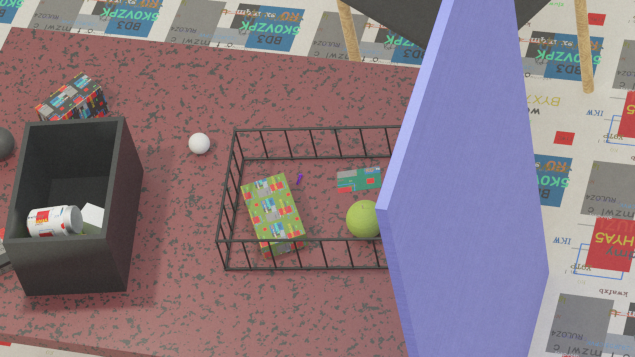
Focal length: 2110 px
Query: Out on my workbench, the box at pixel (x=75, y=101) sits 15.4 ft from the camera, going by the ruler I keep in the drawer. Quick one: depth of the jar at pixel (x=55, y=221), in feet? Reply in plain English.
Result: The jar at pixel (x=55, y=221) has a depth from the camera of 14.4 ft.
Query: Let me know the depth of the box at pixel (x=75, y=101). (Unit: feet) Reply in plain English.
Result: Along the camera's viewing axis, the box at pixel (x=75, y=101) is 15.4 ft out.
